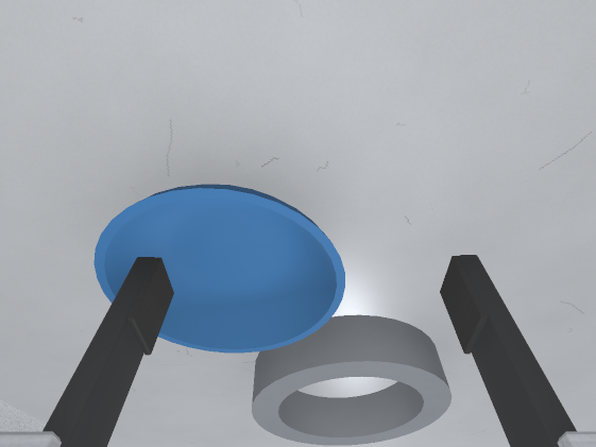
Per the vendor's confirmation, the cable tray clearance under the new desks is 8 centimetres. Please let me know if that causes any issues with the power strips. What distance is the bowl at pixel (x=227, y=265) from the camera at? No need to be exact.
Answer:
14 centimetres
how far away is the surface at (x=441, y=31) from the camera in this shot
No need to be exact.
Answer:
9 centimetres
